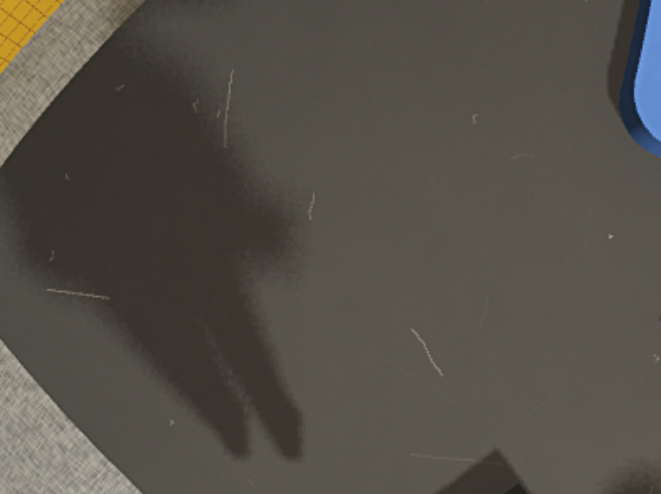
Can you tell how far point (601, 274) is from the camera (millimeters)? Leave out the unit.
163
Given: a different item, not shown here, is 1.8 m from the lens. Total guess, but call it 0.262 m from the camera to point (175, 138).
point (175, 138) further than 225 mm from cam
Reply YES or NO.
NO
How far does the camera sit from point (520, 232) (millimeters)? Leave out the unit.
165
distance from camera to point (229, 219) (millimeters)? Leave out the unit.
170
